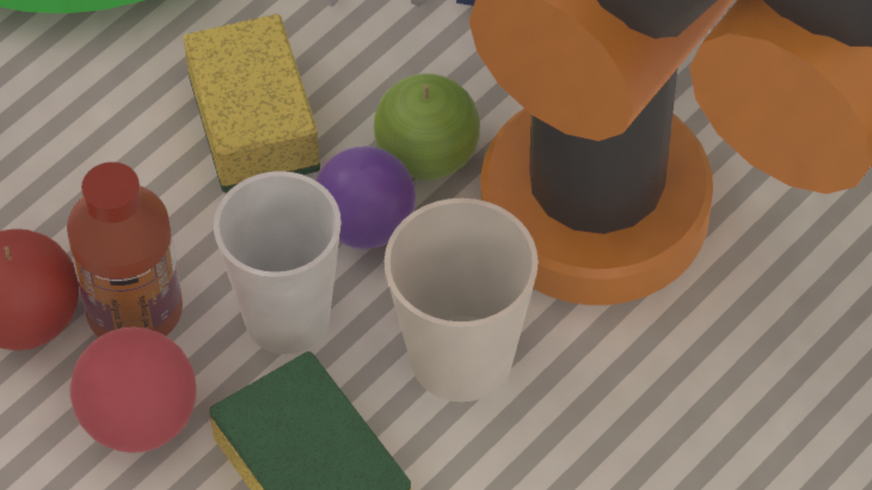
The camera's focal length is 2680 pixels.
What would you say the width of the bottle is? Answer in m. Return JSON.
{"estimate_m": 0.05}

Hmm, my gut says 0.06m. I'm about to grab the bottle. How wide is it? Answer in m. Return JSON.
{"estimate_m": 0.05}

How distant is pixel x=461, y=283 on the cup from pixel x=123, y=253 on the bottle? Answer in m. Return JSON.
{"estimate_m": 0.19}

